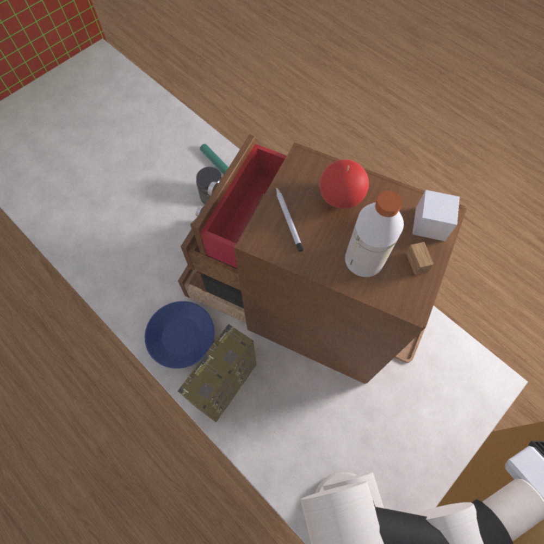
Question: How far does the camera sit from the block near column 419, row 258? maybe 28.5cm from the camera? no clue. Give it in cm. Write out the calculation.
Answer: Real span ≈ 3.1 cm
Edges: (409, 262), (429, 254)
Span in the image = √((429 − 409)² + (262 − 254)²) = 22 px
Focal length ≈ 450 px
Distance = focal length × real span ÷ span in the image = 450 × 3.1 ÷ 22 = 63.4 cm
